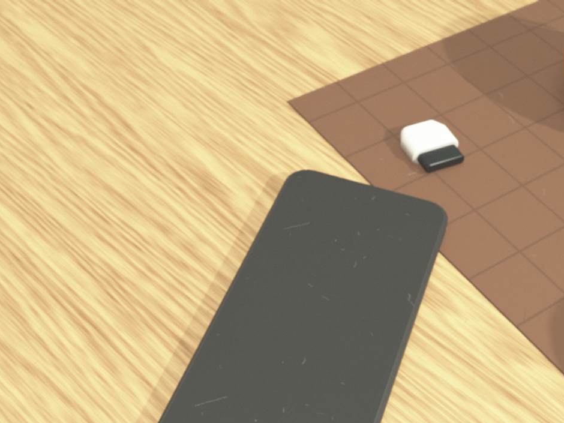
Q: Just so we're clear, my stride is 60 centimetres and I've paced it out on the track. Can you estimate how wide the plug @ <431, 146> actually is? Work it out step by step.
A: Depth ~ 46.7 cm
Opposite edges: (406, 153), (455, 138)
Size in the image = sqrt((455 - 406)**2 + (153 - 138)**2) = 51 px
Focal length ~ 970 px
Physical size = depth * size in the image / focal length = 46.7 * 51 / 970 = 2.5 cm
